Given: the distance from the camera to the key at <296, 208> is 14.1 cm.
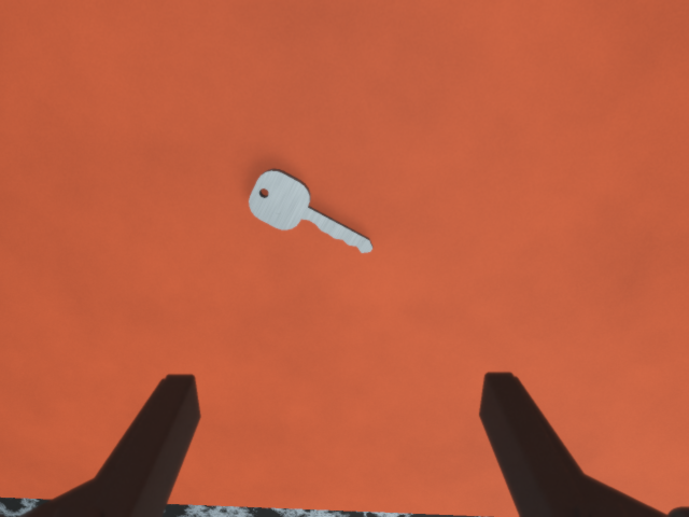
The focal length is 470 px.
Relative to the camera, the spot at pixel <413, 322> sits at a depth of 15.9 cm.
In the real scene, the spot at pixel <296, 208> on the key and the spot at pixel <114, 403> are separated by 11.6 cm, point to point.
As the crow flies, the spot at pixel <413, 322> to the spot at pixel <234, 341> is 6.5 cm.
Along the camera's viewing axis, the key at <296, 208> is 14.1 cm out.
